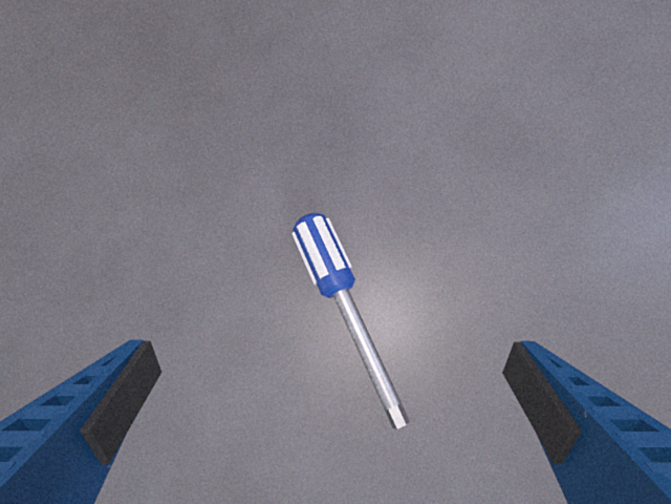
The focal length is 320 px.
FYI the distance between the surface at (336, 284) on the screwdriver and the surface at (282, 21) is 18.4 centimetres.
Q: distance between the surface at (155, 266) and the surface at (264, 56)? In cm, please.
15
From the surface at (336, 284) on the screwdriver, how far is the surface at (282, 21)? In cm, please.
18.4
